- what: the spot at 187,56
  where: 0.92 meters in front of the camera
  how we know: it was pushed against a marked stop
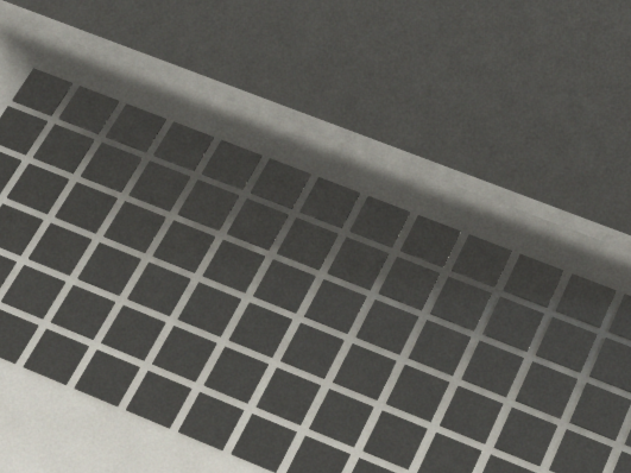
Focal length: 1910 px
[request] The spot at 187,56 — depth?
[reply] 0.92 meters
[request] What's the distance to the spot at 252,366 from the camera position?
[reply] roughly 0.848 meters
